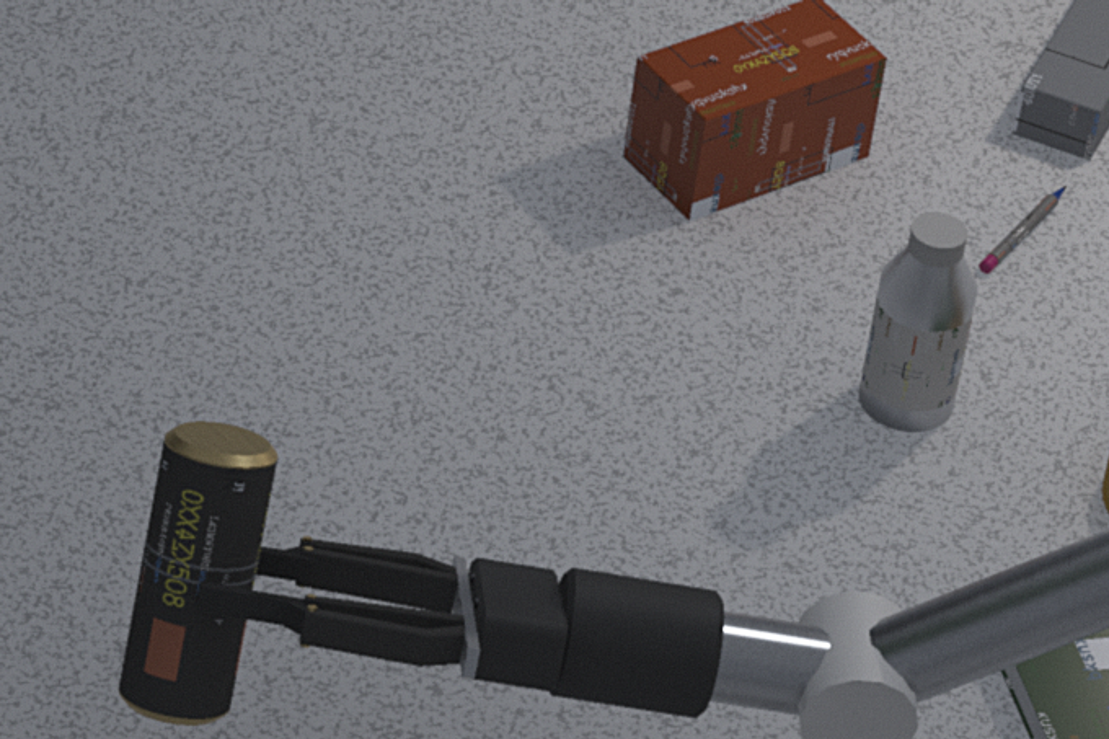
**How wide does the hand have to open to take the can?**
Approx. 0.05 m.

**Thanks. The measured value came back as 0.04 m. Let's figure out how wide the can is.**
0.04 m.

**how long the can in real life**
Approx. 0.11 m.

